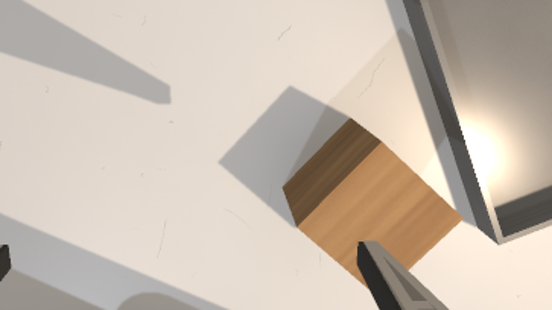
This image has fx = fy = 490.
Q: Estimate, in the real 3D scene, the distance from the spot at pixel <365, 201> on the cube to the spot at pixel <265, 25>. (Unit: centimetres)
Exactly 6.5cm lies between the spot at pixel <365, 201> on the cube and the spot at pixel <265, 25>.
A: I get 6.5cm.
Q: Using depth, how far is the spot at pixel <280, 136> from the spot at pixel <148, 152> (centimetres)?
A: 4.6cm
